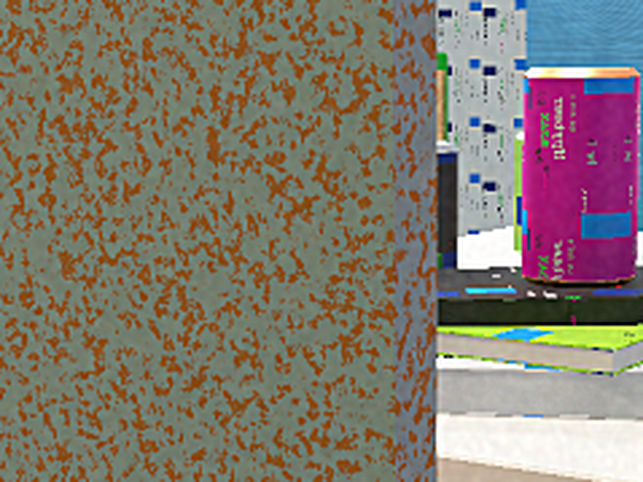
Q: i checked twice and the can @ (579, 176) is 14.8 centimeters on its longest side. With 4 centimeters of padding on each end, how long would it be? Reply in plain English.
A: Going by the figure you gave, it's 22.8 centimeters.
